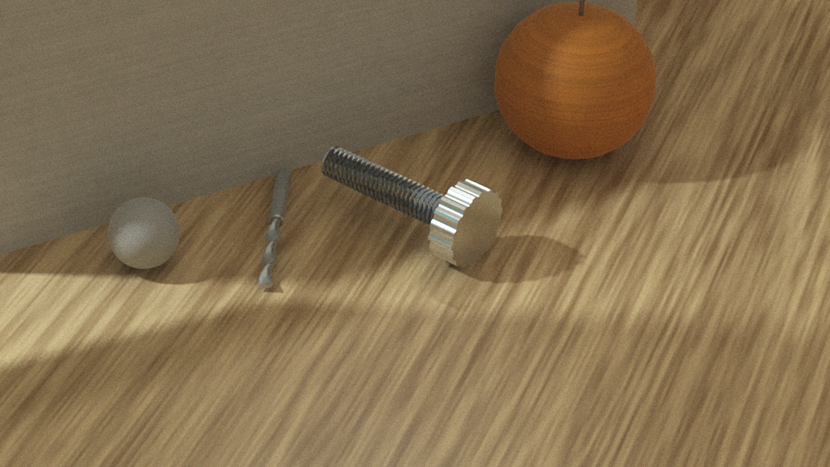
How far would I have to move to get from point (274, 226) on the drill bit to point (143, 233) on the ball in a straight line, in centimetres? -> 7 cm
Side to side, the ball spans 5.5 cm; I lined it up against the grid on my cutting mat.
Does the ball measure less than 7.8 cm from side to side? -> yes
